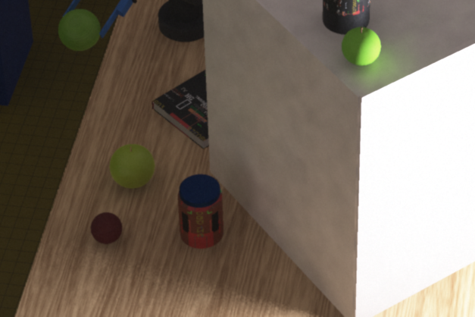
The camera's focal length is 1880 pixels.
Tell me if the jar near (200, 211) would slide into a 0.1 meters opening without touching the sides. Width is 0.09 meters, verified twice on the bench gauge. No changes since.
Yes.
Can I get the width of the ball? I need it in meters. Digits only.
0.06
